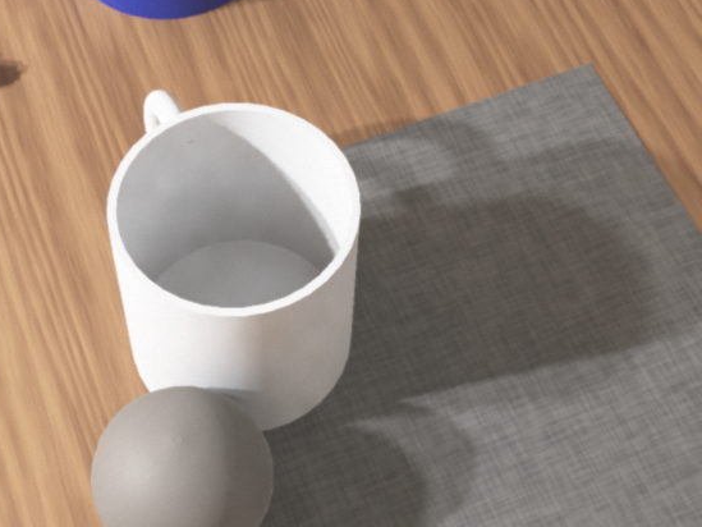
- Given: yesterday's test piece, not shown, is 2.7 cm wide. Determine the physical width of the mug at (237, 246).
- Width-wise, the mug at (237, 246) comes in at 8.8 cm.
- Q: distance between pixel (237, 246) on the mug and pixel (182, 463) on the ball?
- The vector from pixel (237, 246) on the mug to pixel (182, 463) on the ball has a length of 14 cm.
